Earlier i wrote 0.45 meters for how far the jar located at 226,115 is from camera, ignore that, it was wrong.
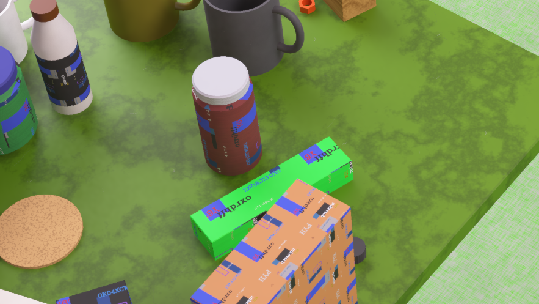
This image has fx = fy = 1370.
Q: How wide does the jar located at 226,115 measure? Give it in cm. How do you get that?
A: Depth ≈ 150.9 cm
Edges: (197, 121), (256, 111)
Apparent size = sqrt((256 - 197)^2 + (121 - 111)^2) = 60 px
True size = depth * apparent size / focal length = 150.9 * 60 / 1370 = 6.6 cm
